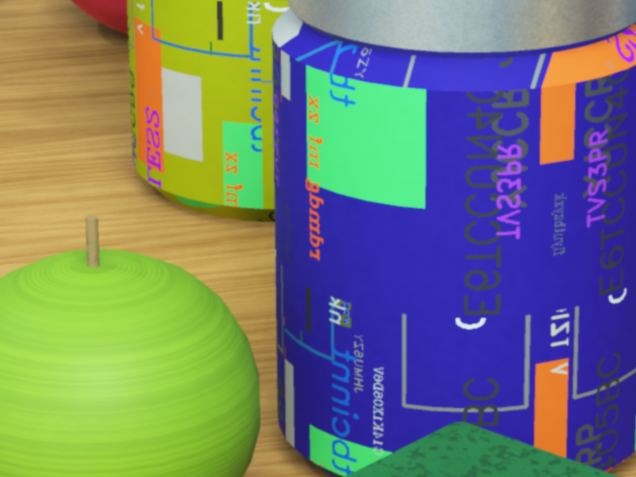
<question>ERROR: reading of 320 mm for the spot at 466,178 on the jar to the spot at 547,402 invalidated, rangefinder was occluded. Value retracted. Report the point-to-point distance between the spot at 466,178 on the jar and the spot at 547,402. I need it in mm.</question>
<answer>54 mm</answer>
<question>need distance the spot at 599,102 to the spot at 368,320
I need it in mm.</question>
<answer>65 mm</answer>
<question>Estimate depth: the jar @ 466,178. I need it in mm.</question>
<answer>584 mm</answer>
